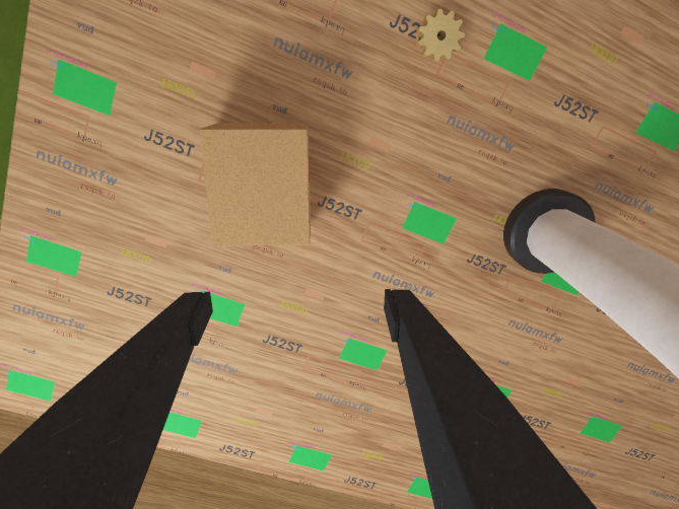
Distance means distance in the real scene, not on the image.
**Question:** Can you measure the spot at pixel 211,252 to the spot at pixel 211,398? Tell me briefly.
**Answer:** It's about 19.4cm.

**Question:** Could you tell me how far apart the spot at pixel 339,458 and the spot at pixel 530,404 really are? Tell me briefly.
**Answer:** Close to 26.1cm.

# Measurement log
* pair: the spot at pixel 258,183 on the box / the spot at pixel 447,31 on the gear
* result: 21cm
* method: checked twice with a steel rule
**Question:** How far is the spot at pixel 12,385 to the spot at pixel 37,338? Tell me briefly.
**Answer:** Straight line: 7.7cm.

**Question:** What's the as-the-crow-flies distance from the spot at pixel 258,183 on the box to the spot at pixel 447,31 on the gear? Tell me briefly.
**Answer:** Using the given value, 21cm.

